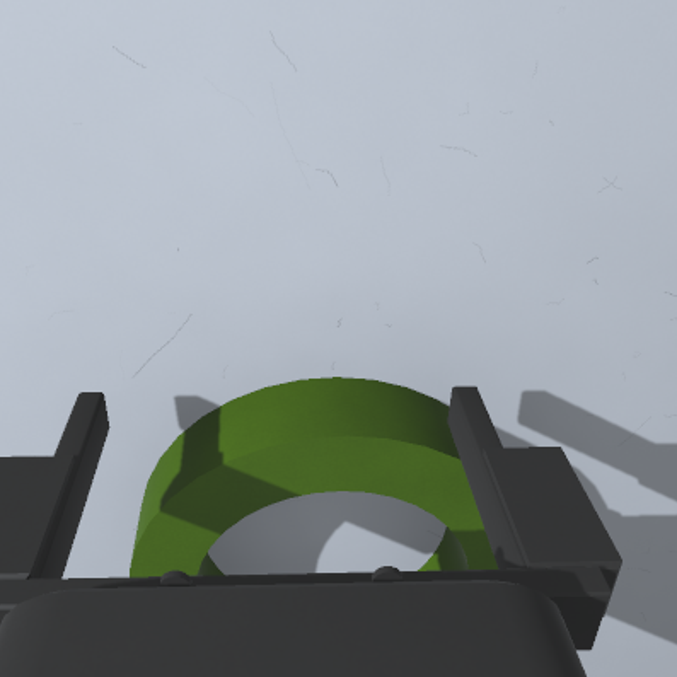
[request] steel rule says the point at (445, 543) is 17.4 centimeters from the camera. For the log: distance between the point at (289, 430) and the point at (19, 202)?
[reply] 6.3 centimeters
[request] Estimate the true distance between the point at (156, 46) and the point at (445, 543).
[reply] 12.7 centimeters
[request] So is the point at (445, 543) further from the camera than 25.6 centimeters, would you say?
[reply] no
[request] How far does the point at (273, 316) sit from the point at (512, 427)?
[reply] 6 centimeters
